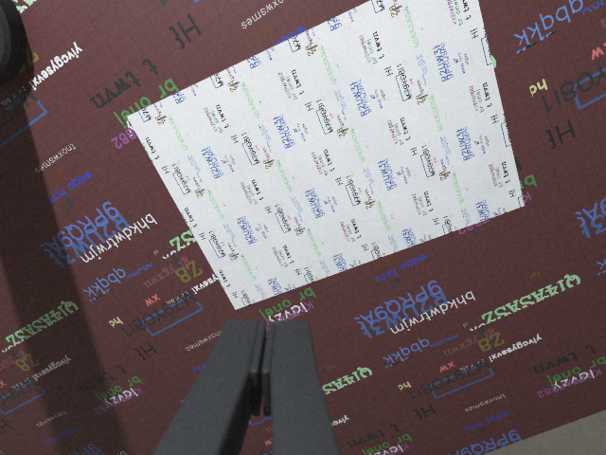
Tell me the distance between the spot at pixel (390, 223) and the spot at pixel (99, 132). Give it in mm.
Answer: ~274 mm
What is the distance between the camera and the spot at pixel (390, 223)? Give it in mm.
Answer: ~354 mm
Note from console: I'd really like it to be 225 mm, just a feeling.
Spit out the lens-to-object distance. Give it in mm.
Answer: ~354 mm
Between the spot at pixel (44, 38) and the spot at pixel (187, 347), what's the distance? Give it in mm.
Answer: ~314 mm
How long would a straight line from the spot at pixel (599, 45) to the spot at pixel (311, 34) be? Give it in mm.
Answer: ~227 mm
